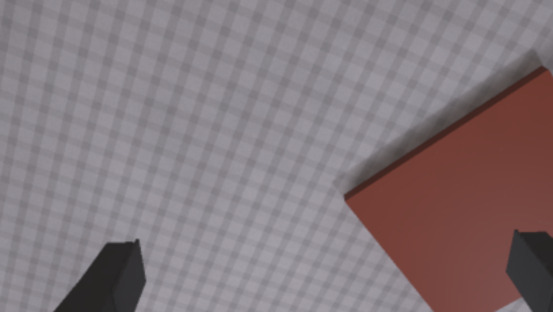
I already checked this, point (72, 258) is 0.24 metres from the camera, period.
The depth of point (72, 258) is 0.24 metres.
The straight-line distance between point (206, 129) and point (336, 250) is 0.083 metres.
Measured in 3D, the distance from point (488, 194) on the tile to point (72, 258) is 0.191 metres.
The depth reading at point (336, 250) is 0.236 metres.
